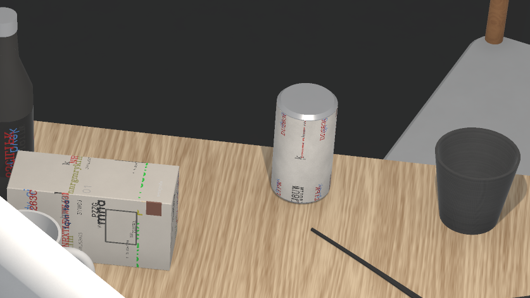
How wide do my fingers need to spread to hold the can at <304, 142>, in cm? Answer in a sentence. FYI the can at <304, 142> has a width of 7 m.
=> 7 m can't be right. It looks like about 7 cm.
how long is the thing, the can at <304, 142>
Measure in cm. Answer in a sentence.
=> It's about 13 cm long.
